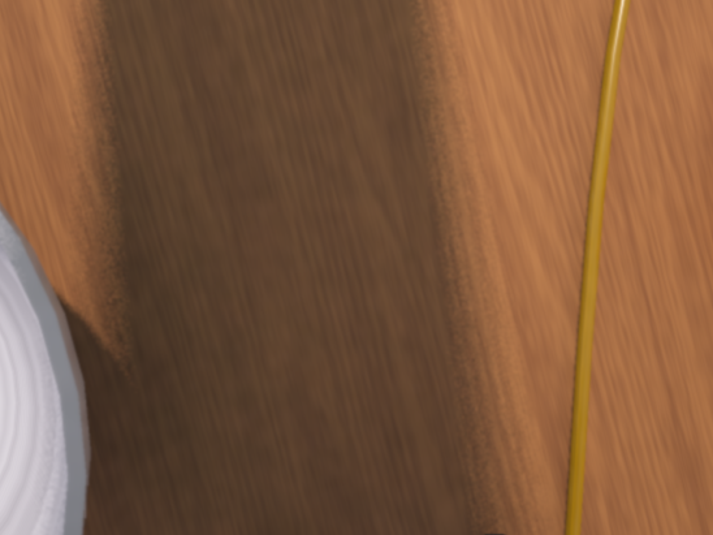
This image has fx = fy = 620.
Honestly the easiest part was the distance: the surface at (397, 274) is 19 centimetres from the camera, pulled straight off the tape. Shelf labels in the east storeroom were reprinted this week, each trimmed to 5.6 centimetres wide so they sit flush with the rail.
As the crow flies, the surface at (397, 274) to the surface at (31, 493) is 11.9 centimetres.
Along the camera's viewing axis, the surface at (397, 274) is 19 centimetres out.
